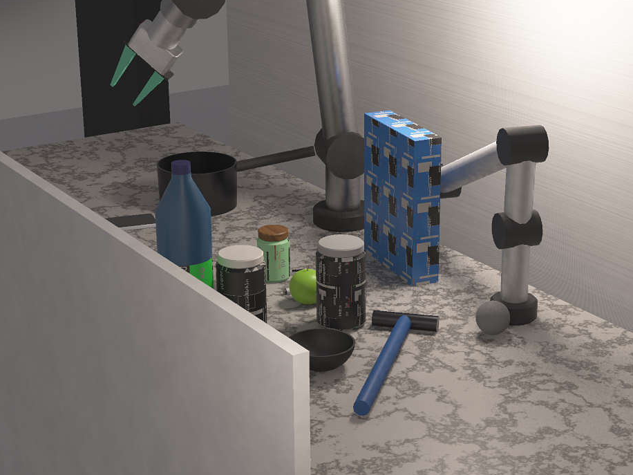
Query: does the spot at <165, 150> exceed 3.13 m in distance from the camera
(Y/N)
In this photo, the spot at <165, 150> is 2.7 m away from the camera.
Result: N
